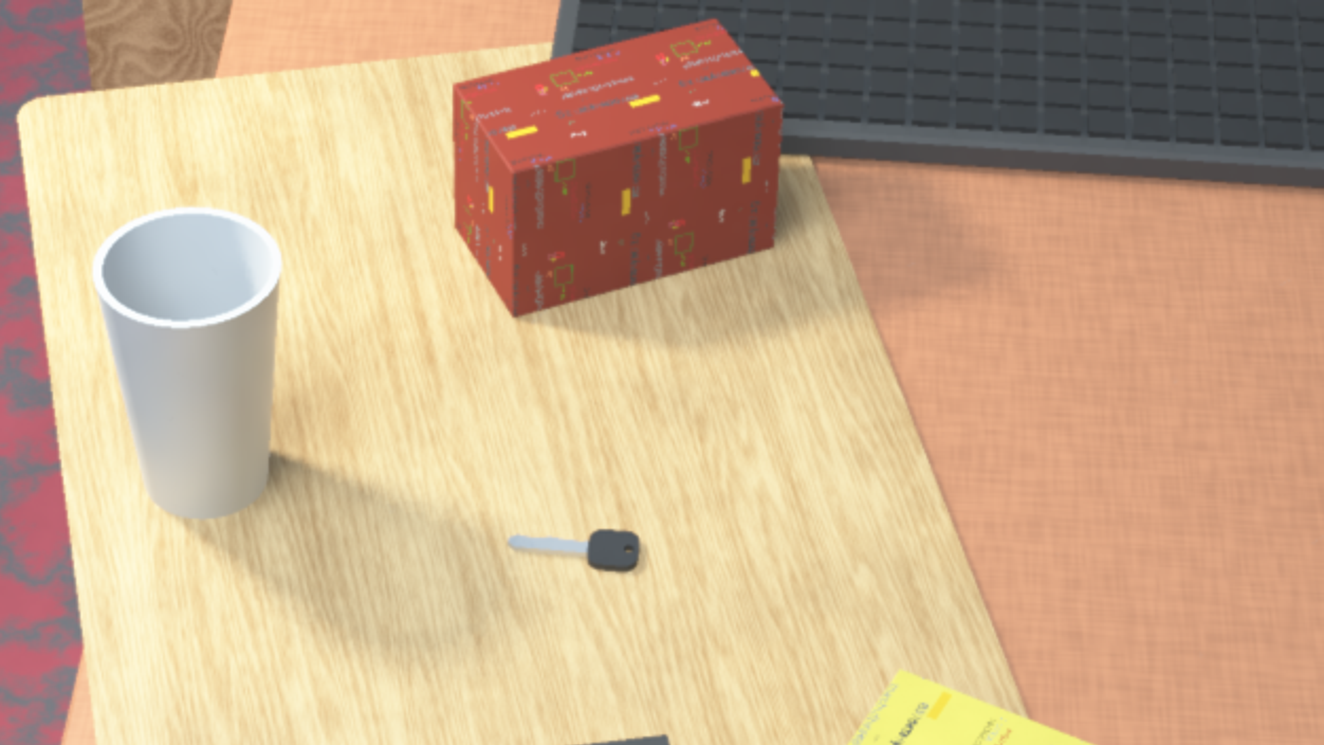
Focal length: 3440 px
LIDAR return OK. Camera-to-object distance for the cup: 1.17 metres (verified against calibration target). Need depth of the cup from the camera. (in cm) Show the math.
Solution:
Distance from the camera = 117.0 cm, as given
There's nothing to calculate: the depth is 117.0 cm.
